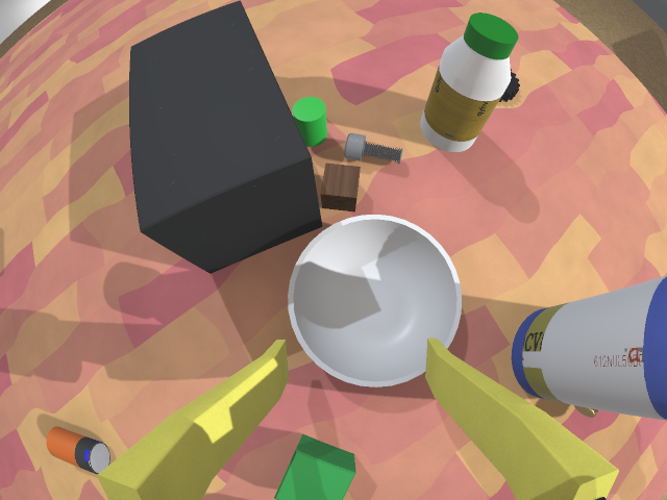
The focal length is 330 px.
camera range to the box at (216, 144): 136 mm
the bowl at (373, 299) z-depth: 198 mm
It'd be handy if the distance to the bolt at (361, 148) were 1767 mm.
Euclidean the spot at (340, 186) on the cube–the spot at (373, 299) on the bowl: 72 mm
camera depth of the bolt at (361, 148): 213 mm
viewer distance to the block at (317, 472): 144 mm
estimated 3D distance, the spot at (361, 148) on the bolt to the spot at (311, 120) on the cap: 39 mm
